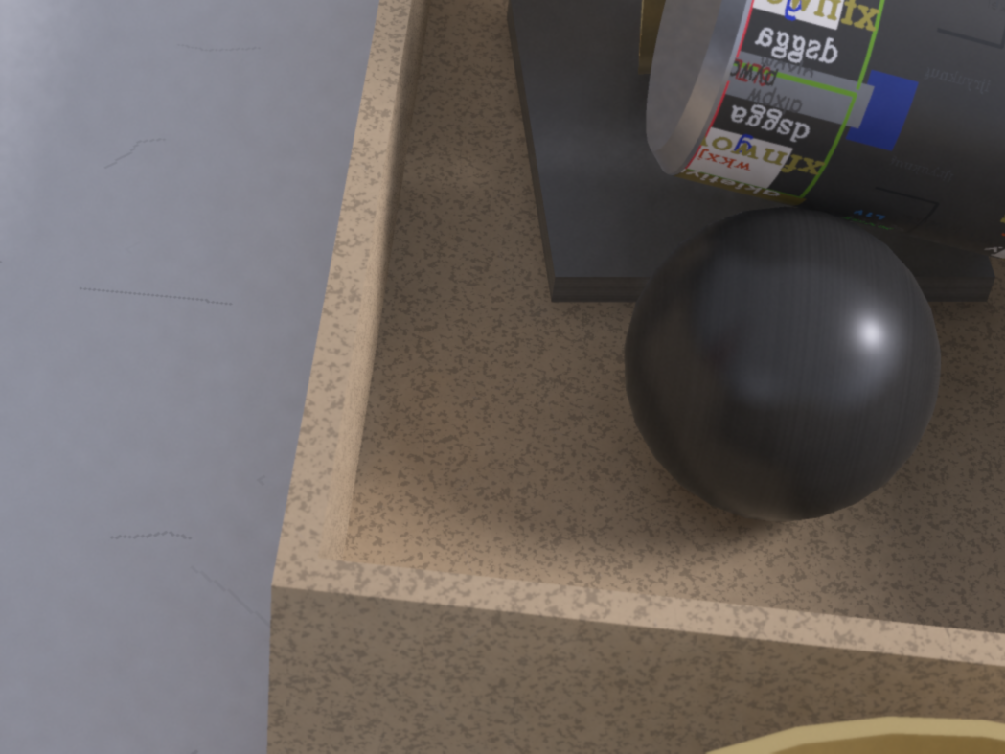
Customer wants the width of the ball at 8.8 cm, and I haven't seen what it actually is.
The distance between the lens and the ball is 43 cm.
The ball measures 6.5 cm across.
